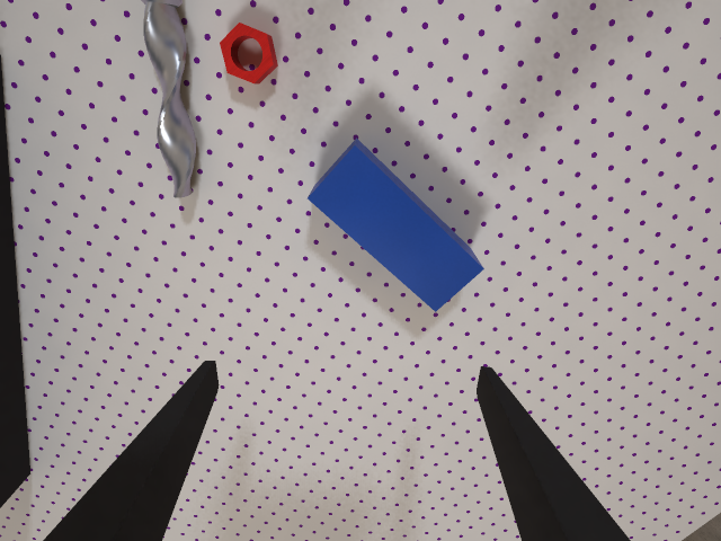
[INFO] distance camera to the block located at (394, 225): 15.2 cm
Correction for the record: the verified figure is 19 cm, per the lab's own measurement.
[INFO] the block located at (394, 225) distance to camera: 19 cm
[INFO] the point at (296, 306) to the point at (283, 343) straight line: 2.5 cm
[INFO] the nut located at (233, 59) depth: 18.4 cm
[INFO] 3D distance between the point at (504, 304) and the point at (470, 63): 12.1 cm
